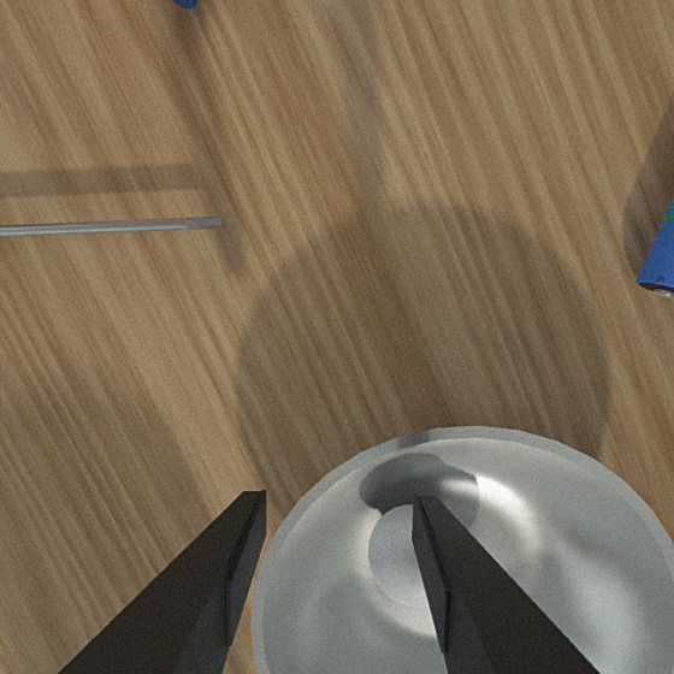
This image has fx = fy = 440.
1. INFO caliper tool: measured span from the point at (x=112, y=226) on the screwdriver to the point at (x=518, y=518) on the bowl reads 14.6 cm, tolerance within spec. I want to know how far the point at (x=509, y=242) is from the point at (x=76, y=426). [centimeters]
14.5
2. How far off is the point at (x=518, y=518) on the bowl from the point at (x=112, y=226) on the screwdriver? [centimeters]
14.6
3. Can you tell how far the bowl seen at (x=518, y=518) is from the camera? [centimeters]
13.5
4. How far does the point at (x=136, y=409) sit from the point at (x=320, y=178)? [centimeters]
9.1
